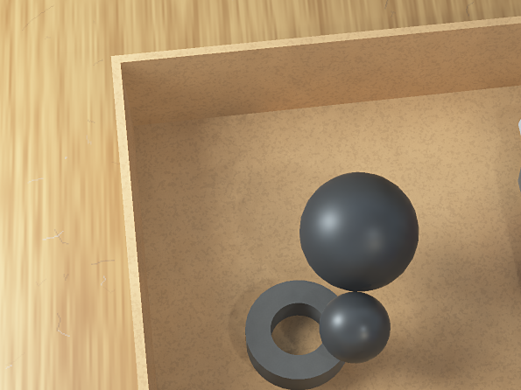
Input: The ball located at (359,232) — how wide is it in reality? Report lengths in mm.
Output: 65 mm.
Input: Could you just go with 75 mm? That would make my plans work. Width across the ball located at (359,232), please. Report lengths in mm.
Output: 65 mm.
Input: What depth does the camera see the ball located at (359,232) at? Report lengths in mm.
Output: 683 mm.
